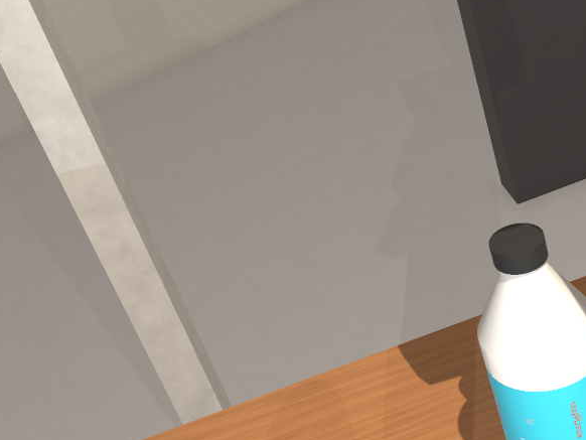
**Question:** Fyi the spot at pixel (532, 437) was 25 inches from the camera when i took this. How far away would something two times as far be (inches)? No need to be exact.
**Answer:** 50 inches

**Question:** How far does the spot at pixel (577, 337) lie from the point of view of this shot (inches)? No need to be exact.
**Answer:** roughly 24 inches

